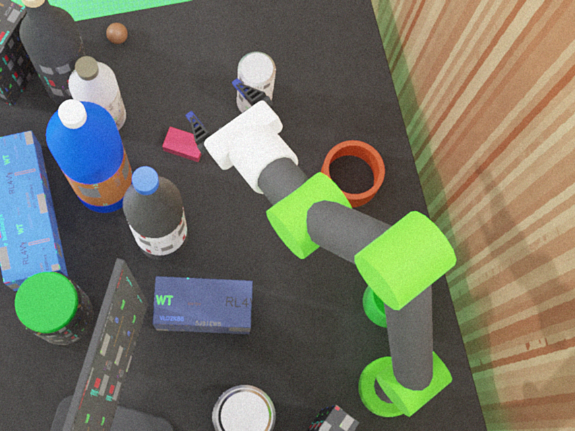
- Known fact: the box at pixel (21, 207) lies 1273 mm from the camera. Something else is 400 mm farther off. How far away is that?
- It works out to 1673 mm.
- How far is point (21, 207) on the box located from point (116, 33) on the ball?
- 314 mm
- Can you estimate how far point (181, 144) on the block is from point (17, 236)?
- I get 276 mm.
